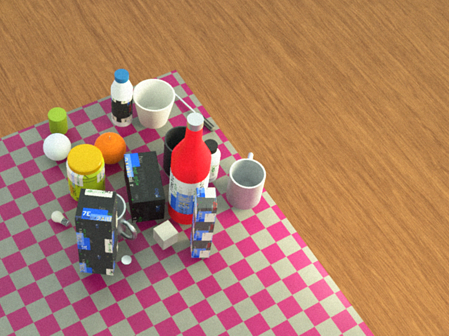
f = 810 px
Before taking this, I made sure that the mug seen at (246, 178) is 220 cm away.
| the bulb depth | 207 cm. |
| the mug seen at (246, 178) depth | 220 cm. |
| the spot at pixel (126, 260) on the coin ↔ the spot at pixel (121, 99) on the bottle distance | 44 cm. |
